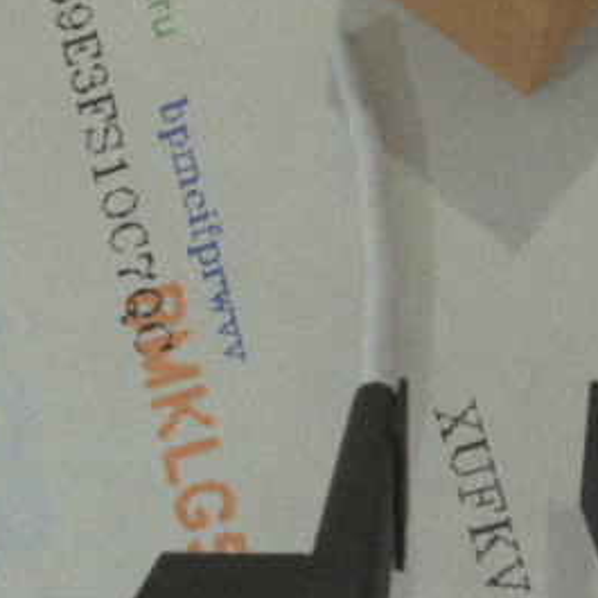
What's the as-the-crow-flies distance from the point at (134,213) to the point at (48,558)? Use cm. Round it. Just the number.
8
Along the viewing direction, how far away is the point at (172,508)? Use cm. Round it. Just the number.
14
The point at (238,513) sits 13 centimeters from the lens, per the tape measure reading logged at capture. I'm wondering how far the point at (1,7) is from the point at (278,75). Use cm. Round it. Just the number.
7
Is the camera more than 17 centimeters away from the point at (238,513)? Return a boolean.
False
